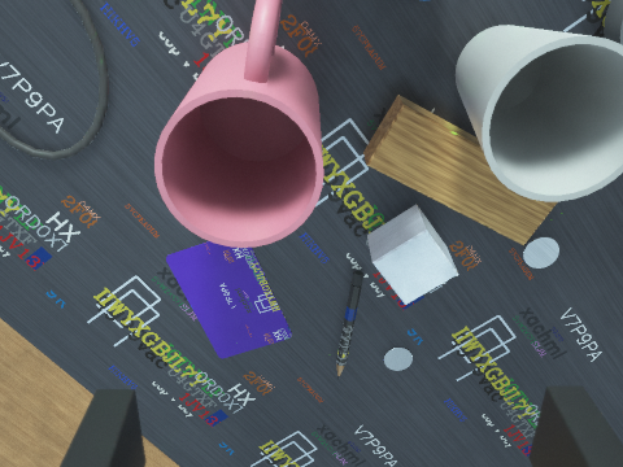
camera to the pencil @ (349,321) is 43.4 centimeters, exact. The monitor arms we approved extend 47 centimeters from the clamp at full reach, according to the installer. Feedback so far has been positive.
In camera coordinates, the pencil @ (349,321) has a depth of 43.4 centimeters.
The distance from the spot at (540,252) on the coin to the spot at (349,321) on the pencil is 13.8 centimeters.
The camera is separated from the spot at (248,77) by 26.8 centimeters.
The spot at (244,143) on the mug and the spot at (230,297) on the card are 11.6 centimeters apart.
